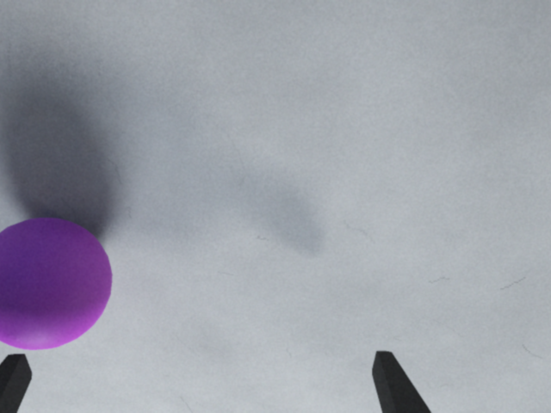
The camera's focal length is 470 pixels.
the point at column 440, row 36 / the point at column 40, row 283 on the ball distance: 0.12 m.
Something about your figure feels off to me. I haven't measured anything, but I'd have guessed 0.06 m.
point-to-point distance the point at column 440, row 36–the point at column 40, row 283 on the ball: 0.12 m.
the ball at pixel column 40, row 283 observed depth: 0.12 m.
